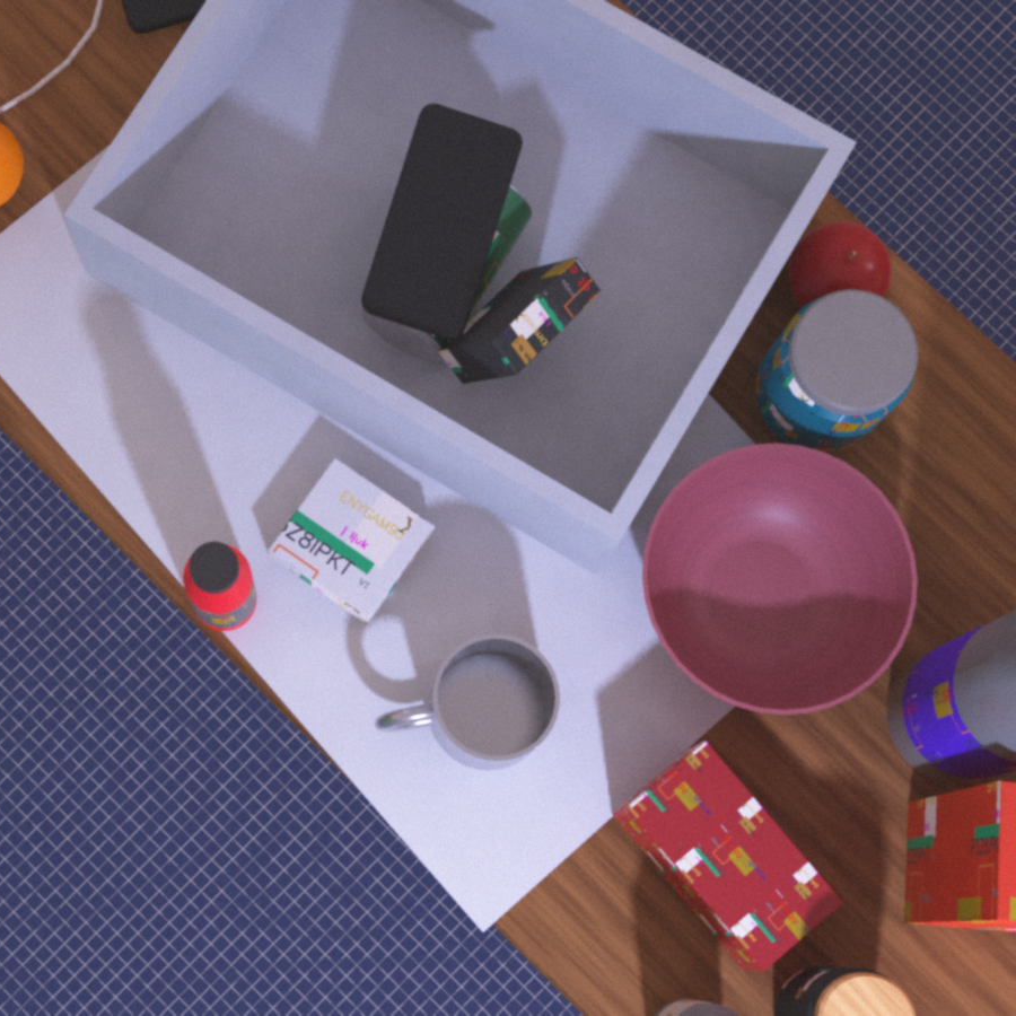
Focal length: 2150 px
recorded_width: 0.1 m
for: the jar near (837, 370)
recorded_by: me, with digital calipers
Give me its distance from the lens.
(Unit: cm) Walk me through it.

Physical span ≈ 10.0 cm (from the question)
Opposite edges: (789, 324), (883, 417)
Span in the image = √((883 − 789)² + (417 − 324)²) = 132 px
Depth = focal length × physical span ÷ span in the image = 2150 × 10.0 ÷ 132 = 162.9 cm
